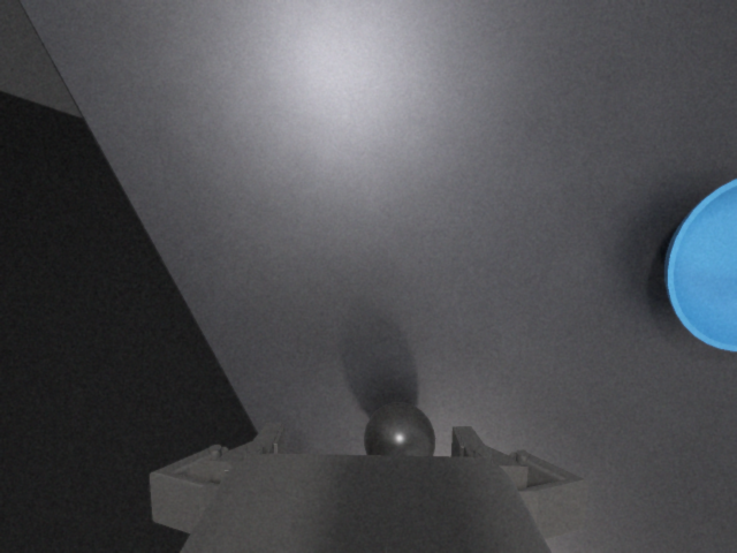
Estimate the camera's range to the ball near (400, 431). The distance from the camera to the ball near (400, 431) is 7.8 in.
7.8 in
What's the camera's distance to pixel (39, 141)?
19.2 in
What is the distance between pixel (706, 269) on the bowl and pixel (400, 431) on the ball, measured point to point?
7.7 in
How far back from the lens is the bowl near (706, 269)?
8.6 in
